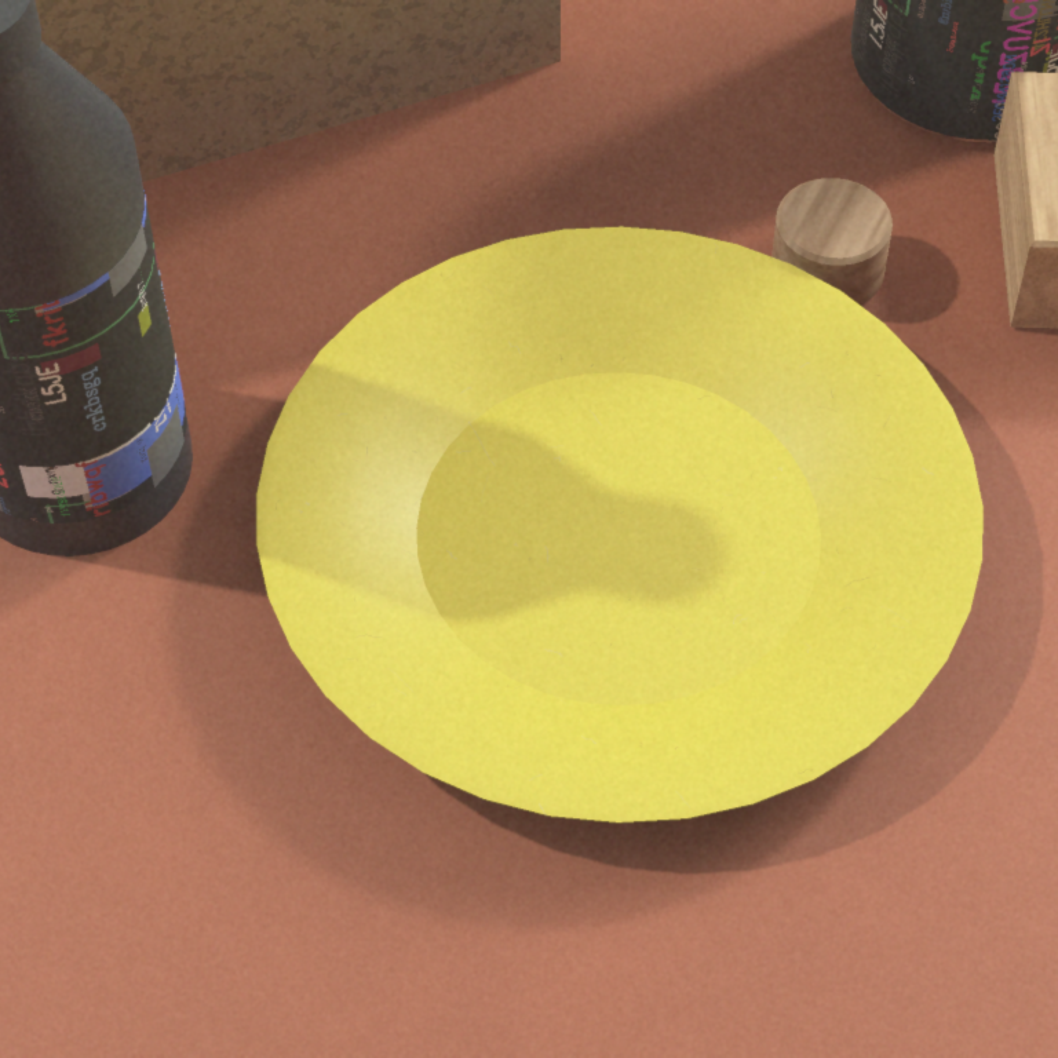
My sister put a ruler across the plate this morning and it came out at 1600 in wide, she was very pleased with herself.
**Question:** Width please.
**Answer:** That 1600 in doesn't fit this picture. I'd estimate 7.2 in.

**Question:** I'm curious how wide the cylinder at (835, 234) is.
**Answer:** Just about 1.3 in.

